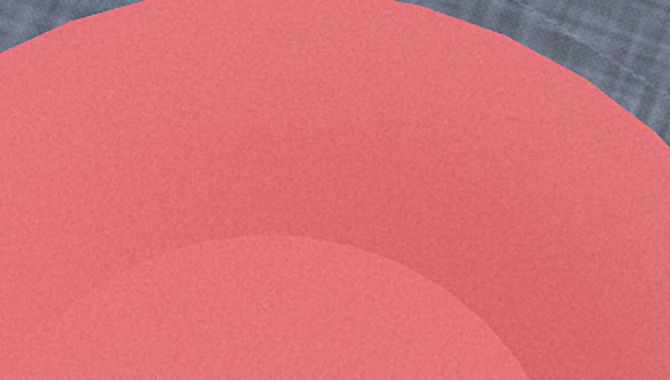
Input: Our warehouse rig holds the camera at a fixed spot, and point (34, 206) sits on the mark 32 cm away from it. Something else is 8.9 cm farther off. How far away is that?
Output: 40.9 cm
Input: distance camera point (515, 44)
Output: Around 32.3 cm
